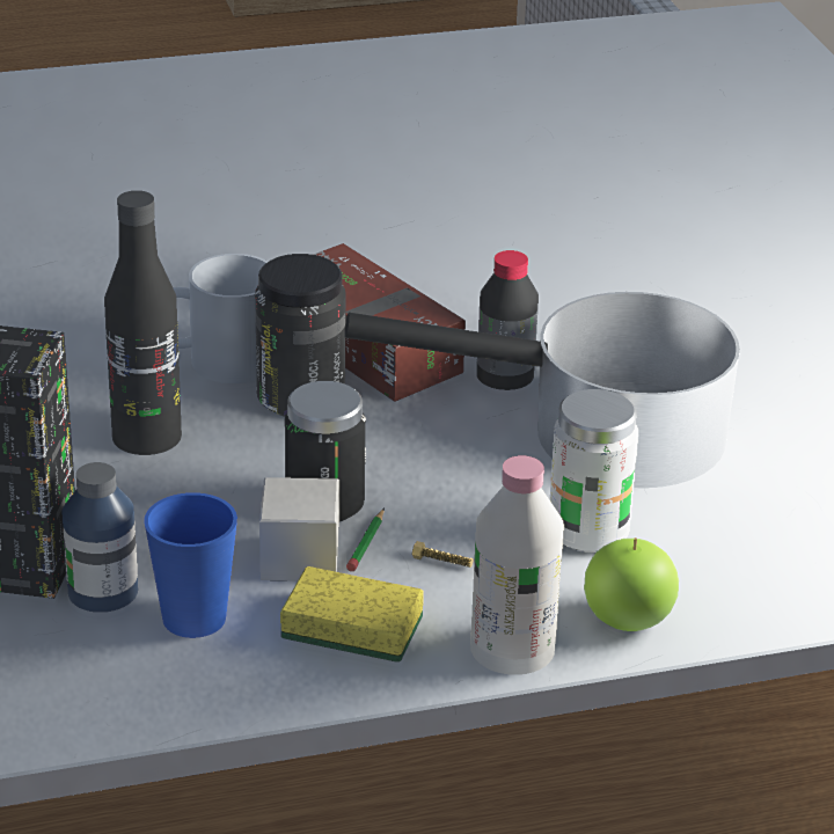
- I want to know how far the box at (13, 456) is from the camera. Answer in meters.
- 1.75 m
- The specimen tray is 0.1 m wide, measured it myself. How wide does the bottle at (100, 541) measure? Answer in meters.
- 0.05 m
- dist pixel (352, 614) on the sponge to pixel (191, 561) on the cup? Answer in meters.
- 0.13 m
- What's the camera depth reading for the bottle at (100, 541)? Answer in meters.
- 1.77 m
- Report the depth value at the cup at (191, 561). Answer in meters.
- 1.73 m
